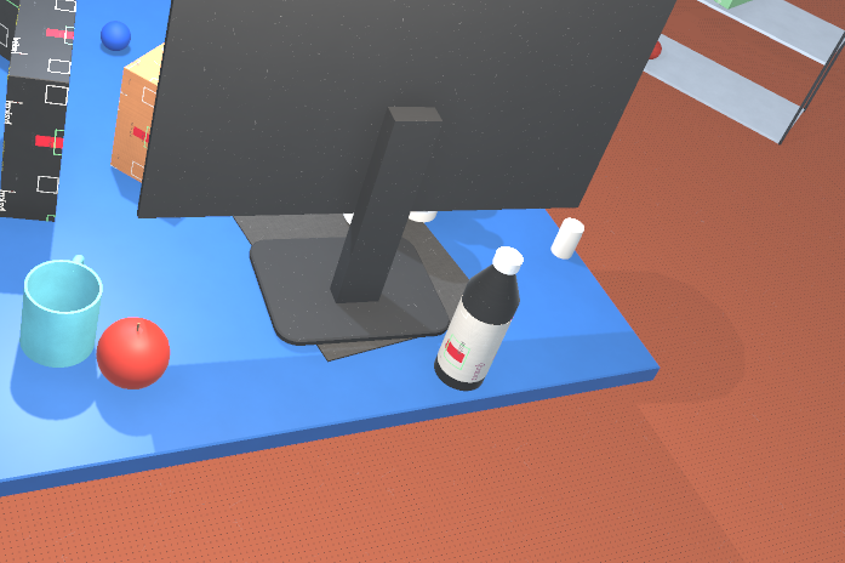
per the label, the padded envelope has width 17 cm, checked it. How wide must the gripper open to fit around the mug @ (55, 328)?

7.6 cm

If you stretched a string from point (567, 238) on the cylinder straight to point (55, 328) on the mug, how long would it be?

69.3 cm

